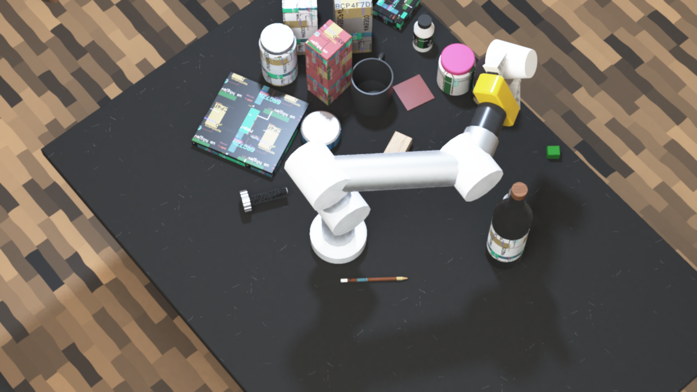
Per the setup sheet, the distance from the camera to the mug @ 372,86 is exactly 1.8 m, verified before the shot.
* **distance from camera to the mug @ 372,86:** 1.8 m.
